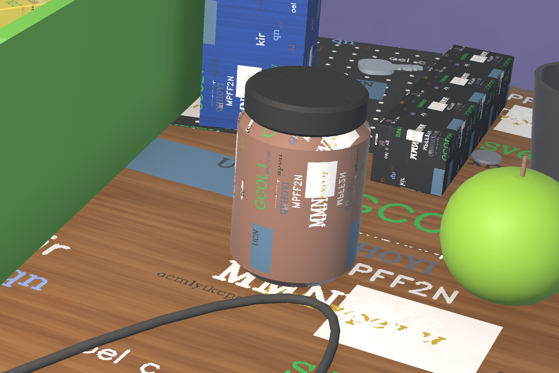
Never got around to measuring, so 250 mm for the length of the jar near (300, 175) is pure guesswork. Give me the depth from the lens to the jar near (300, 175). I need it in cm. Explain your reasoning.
Real span ≈ 11.1 cm
Opposite edges: (294, 287), (307, 66)
Span in pixels = √((307 − 294)² + (287 − 66)²) = 221 px
Focal length ≈ 1210 px
Distance = focal length × real span / span in pixels = 1210 × 11.1 / 221 = 60.8 cm
